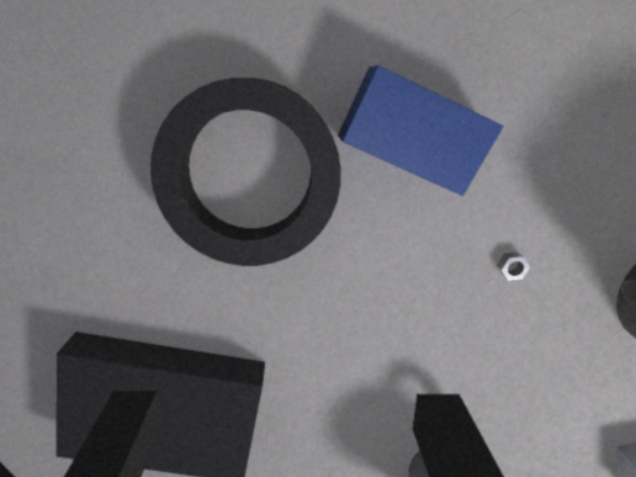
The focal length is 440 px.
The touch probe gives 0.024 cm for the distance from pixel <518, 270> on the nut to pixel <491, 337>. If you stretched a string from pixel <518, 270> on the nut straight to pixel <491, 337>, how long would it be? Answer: I think there's been a mix-up: it looks like 5.5 cm, not 0.024 cm.
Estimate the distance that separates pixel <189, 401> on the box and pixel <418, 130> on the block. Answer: 22.9 cm.
